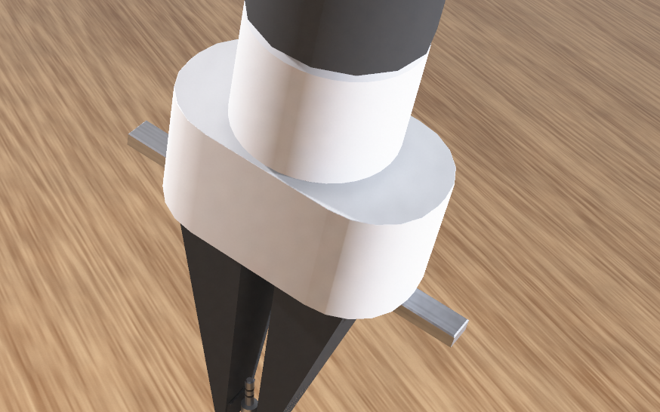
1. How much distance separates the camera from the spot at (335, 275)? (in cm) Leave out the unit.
40.3
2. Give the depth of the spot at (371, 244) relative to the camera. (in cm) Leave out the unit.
39.1
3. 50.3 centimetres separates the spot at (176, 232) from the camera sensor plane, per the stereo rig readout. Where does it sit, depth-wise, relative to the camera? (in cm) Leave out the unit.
50.3
